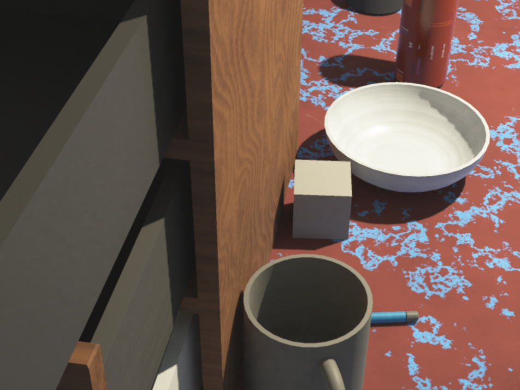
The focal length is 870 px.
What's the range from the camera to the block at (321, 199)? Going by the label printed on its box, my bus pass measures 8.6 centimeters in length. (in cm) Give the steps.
Physical size ~ 4.4 cm
Opposite edges: (294, 198), (351, 200)
Size in pixels = sqrt((351 - 294)**2 + (200 - 198)**2) = 57 px
Distance from the camera = focal length * physical size / size in pixels = 870 * 4.4 / 57 = 67.2 cm
